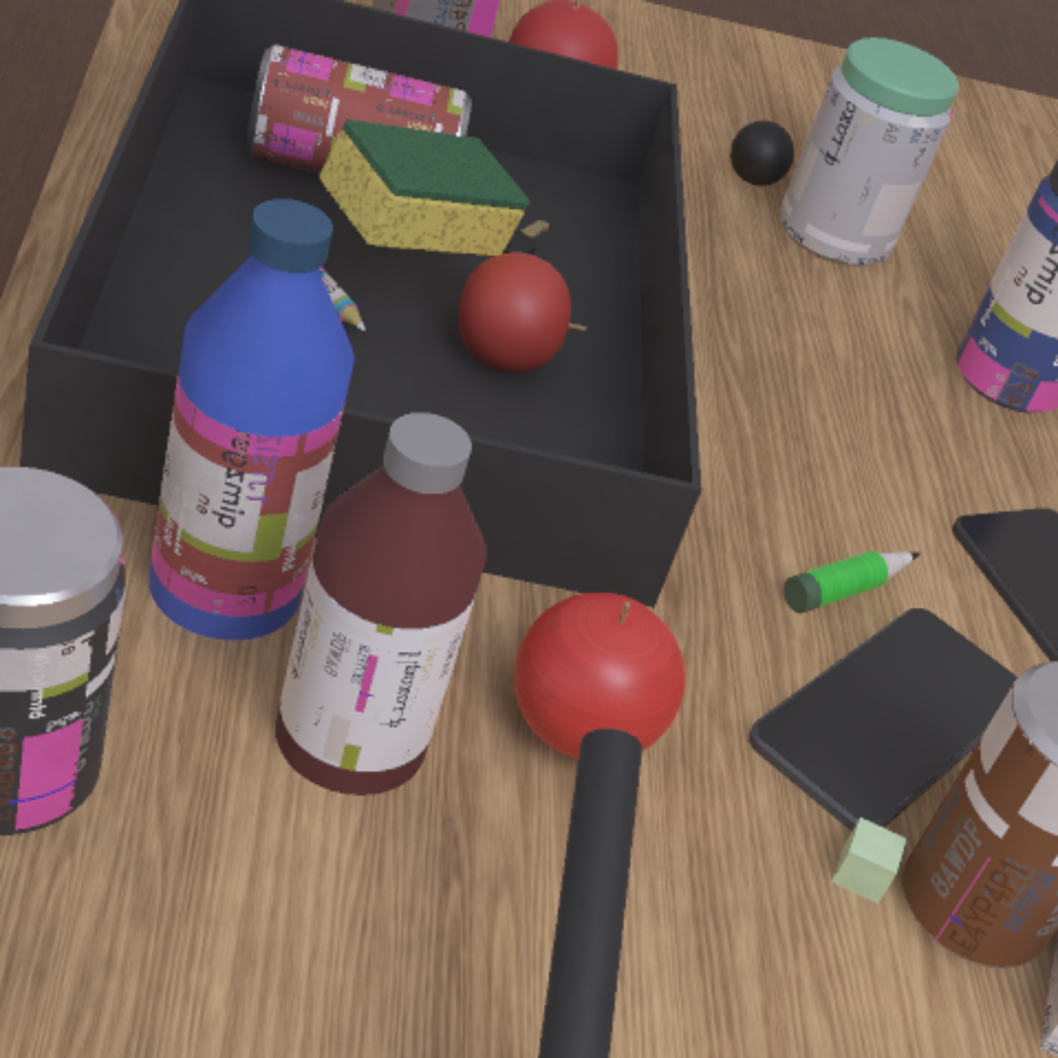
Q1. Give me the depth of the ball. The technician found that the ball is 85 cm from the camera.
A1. 85 cm.

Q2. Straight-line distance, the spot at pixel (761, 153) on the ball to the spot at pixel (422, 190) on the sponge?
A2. About 26 cm.

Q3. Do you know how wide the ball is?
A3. About 3 cm.

